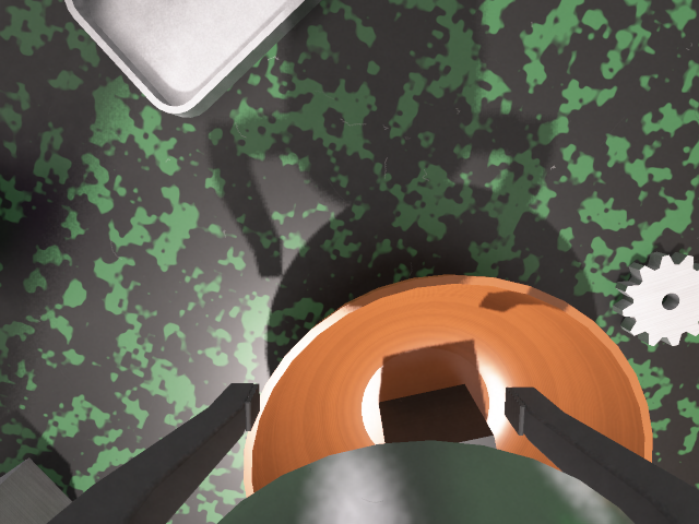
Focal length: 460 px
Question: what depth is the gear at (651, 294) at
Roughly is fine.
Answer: Approximately 20 centimeters

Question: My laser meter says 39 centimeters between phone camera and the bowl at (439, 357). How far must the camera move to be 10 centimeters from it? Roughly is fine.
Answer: 29 centimeters

